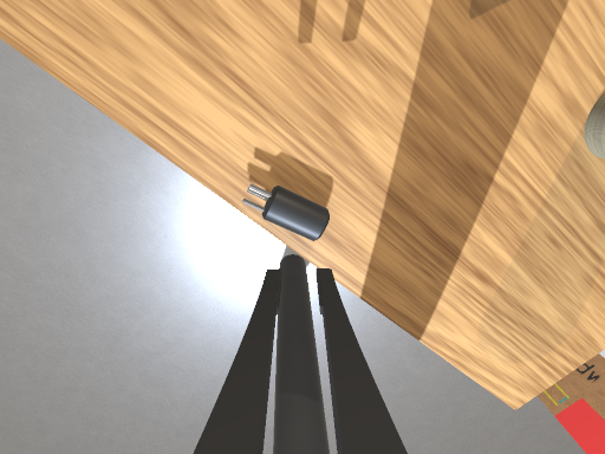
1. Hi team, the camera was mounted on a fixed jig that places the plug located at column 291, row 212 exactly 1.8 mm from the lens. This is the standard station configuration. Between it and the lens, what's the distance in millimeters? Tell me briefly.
Roughly 226 mm. The 1.8 mm figure must have the wrong number or unit.
